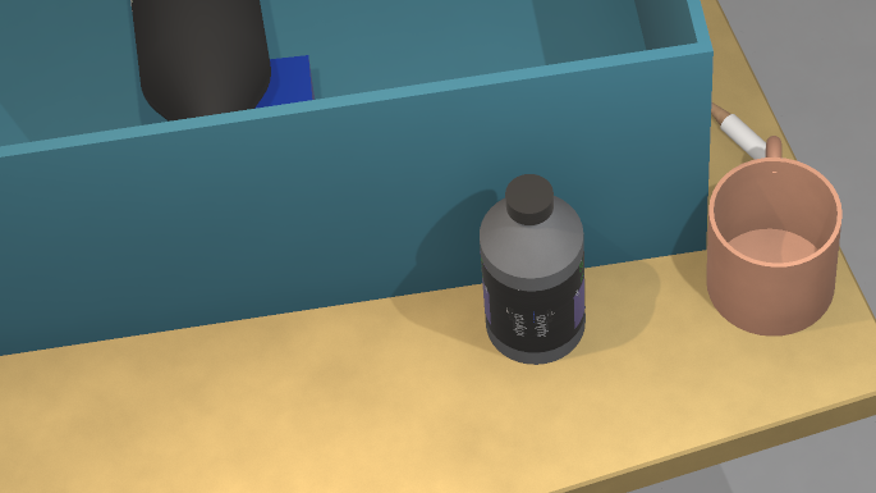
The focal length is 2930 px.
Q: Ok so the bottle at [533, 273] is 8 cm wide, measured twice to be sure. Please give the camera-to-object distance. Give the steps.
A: Actual size ~ 8.0 cm, as given
Edge pixels: (483, 270), (584, 268)
Size in the image = sqrt((584 - 483)**2 + (270 - 268)**2) = 101 px
Distance = focal length * actual size / size in the image = 2930 * 8.0 / 101 = 232.1 cm
